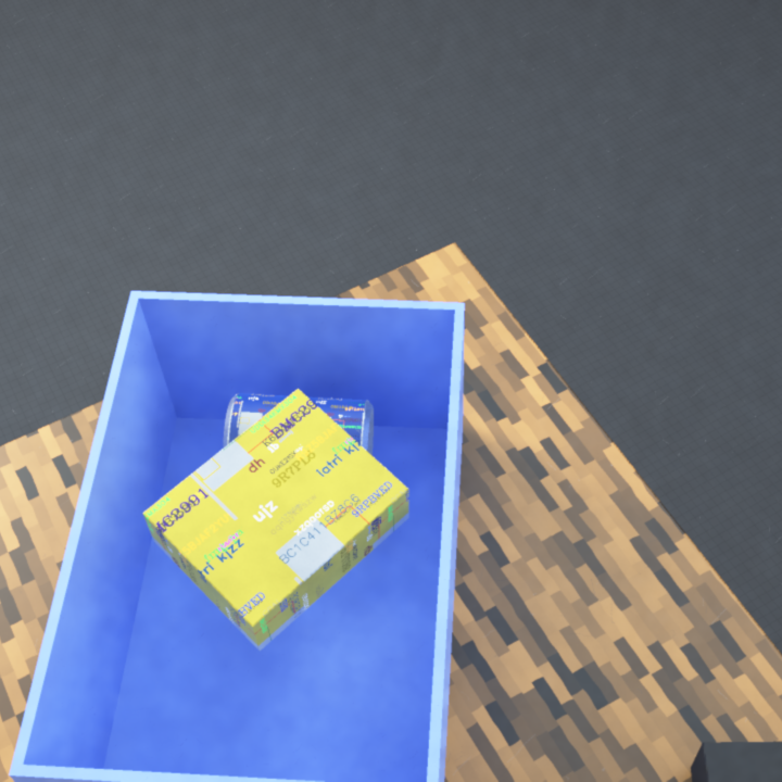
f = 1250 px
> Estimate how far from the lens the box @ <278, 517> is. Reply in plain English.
That's 33.6 inches.
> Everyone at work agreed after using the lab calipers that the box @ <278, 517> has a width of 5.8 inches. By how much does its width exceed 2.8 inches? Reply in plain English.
That would be 3 inches.
